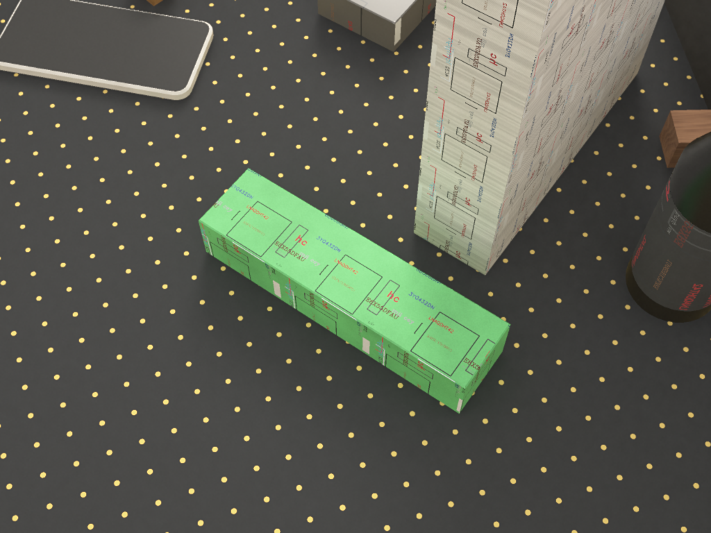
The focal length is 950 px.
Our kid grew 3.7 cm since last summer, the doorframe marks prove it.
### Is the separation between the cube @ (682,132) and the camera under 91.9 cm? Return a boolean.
True

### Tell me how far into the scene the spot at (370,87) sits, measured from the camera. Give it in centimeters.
66.9 cm.

